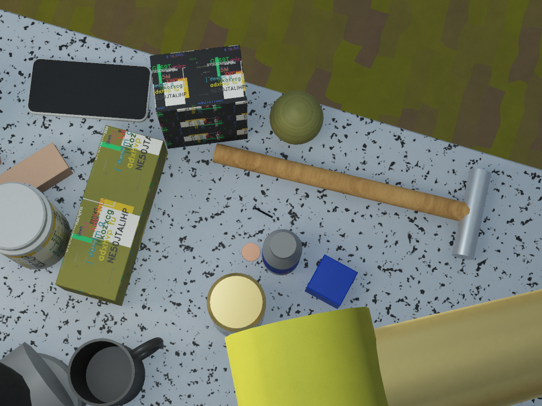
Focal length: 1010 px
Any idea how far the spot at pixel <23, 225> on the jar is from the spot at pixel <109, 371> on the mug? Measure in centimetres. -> Approx. 22.7 centimeters
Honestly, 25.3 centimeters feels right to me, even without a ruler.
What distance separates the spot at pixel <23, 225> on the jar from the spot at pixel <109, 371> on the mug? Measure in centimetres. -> Approx. 22.7 centimeters
